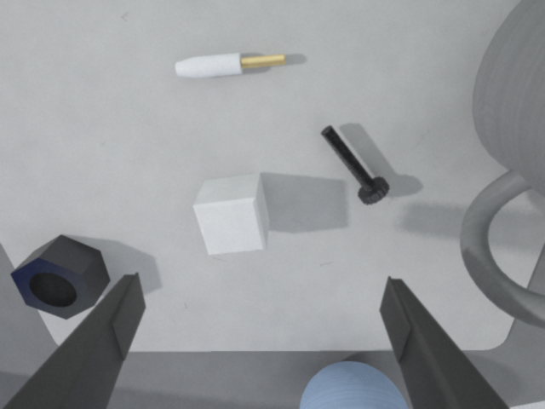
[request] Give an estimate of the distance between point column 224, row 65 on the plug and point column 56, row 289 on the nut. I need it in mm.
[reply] The vector from point column 224, row 65 on the plug to point column 56, row 289 on the nut has a length of 160 mm.
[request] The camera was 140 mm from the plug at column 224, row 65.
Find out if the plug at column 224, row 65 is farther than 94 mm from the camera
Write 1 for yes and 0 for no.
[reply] 1
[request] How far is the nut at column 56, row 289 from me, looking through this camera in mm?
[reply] The nut at column 56, row 289 sits 204 mm from the camera.
